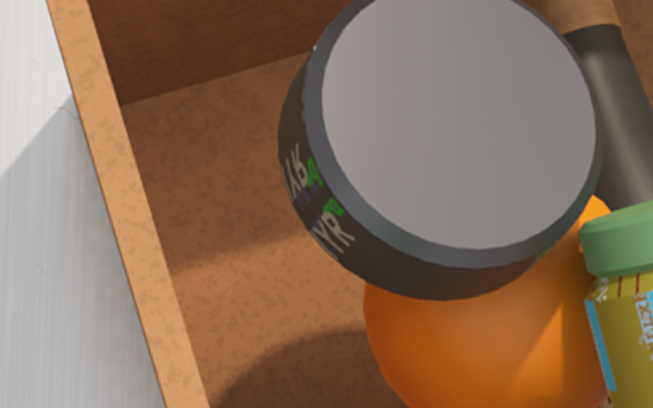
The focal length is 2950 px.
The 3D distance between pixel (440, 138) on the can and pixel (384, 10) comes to 39 millimetres.
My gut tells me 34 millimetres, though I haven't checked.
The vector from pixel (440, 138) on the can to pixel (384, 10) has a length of 39 millimetres.
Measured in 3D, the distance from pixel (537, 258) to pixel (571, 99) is 45 millimetres.
